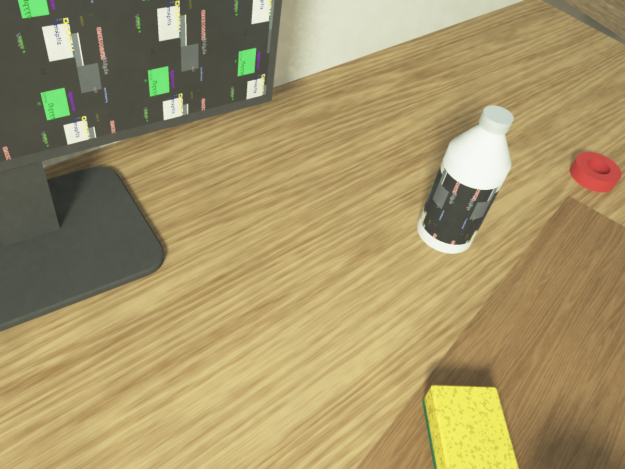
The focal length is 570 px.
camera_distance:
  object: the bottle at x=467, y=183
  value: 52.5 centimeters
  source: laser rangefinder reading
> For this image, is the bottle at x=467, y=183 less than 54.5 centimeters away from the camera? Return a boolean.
true
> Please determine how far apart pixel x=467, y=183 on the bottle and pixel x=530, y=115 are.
It comes to 33.2 centimeters.
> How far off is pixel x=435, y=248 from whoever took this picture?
It's 59.3 centimeters away.
